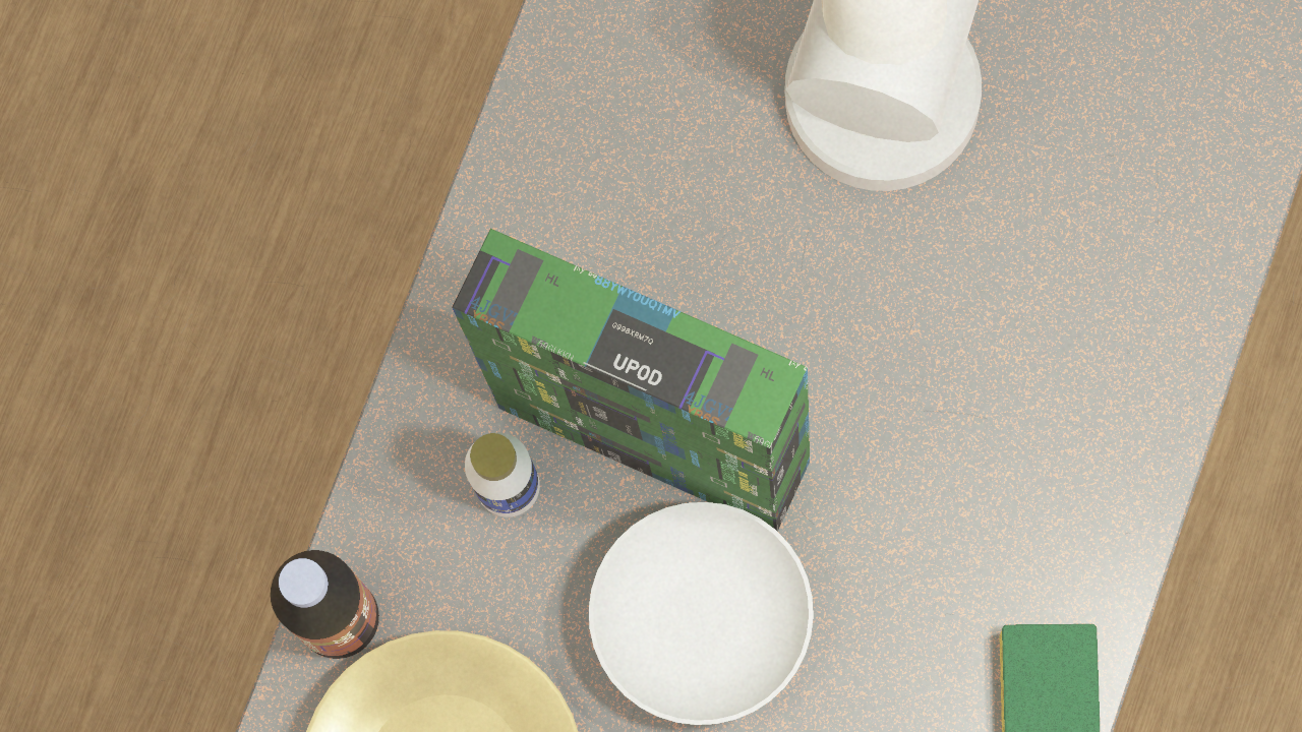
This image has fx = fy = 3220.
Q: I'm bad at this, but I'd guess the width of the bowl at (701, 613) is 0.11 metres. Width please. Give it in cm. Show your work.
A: Depth ≈ 217.9 cm
Endpoints: (602, 564), (800, 663)
Apparent span = √((800 - 602)² + (663 - 564)²) = 221 px
Real span = depth · apparent span / focal length = 217.9 · 221 / 3220 = 15.0 cm
